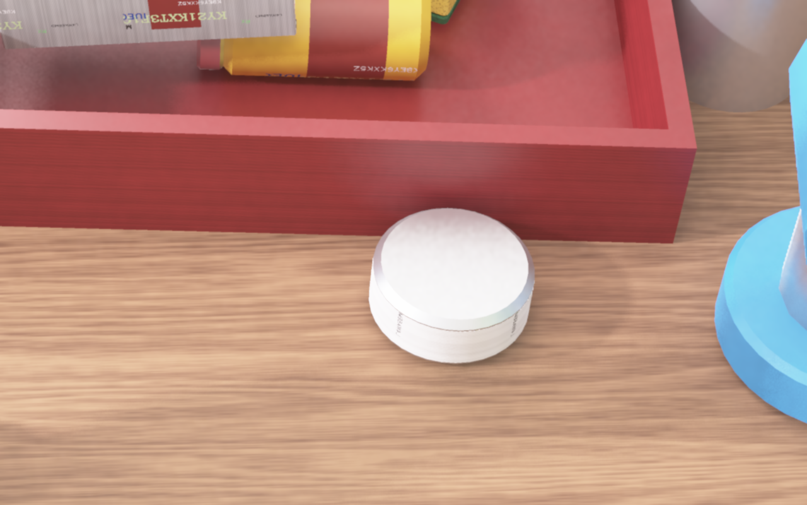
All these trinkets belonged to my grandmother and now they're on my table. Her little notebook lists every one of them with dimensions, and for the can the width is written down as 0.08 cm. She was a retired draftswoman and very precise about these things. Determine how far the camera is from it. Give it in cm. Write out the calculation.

0.08 cm can't be right, so I'll go by the picture.
Real size ≈ 8.4 cm
Edges: (371, 270), (530, 301)
Apparent size = √((530 - 371)² + (301 - 270)²) = 162 px
Focal length ≈ 2330 px
Depth = focal length · real size / apparent size = 2330 · 8.4 / 162 = 120.8 cm
